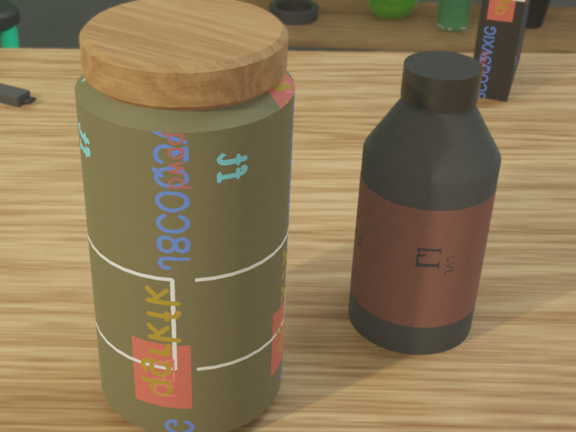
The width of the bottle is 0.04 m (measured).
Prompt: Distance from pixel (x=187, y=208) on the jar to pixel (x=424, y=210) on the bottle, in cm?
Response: 8.3 cm

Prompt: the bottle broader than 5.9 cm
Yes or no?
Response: no

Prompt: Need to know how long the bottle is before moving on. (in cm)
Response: 9.6 cm

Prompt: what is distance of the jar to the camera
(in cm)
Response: 22 cm

